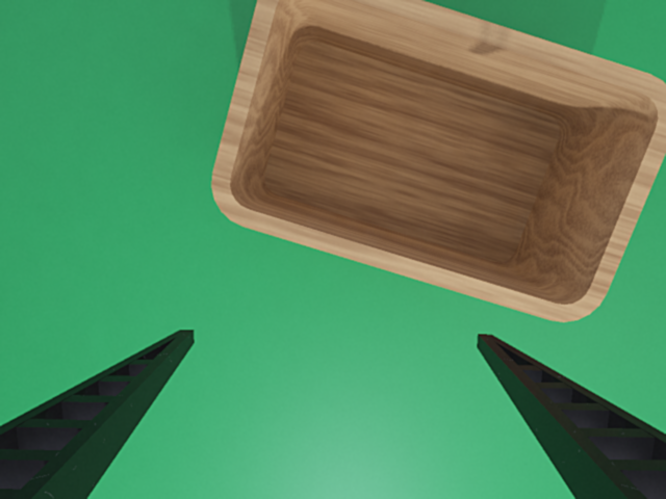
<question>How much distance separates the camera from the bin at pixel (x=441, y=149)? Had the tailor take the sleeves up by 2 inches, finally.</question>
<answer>It's 9.8 inches away.</answer>
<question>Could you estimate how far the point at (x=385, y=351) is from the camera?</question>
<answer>I'd estimate 10.7 inches.</answer>
